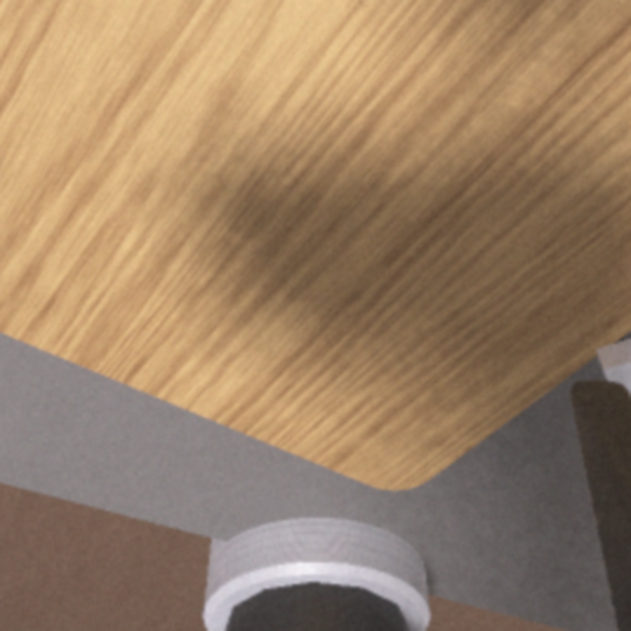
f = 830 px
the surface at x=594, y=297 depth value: 0.242 m
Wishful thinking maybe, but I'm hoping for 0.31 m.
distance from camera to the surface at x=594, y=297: 0.242 m
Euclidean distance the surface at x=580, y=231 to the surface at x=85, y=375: 0.157 m
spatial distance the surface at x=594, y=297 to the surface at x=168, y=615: 1.922 m
